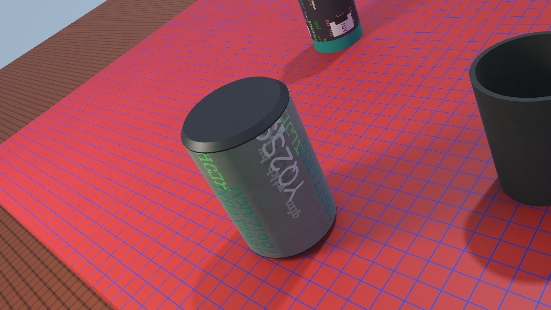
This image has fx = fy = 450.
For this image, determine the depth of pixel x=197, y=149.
approximately 26.4 centimetres
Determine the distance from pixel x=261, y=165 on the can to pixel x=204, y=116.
approximately 5.2 centimetres
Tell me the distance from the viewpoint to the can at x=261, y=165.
approximately 26.5 centimetres
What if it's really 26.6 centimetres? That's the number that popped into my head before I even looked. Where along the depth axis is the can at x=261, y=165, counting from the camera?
approximately 26.5 centimetres
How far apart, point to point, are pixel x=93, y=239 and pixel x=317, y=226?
approximately 23.1 centimetres
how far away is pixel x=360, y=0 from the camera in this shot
approximately 60.6 centimetres
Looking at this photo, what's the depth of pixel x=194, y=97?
approximately 57 centimetres
